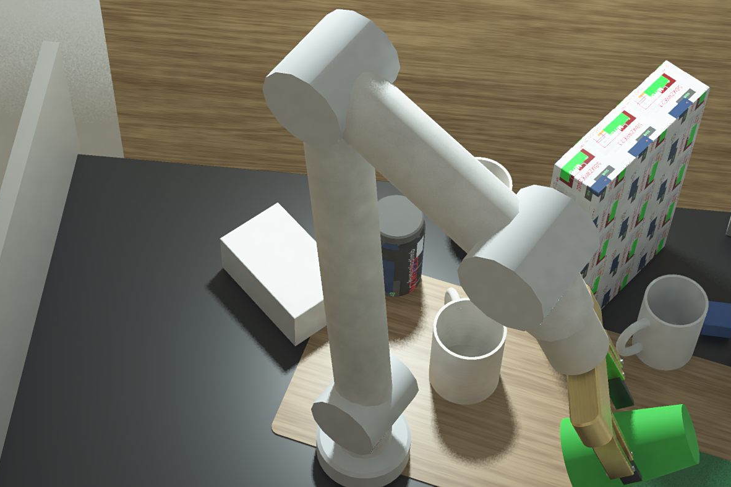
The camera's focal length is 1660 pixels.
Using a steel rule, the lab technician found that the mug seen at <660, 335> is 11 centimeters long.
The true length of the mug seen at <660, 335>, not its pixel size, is 11 centimeters.
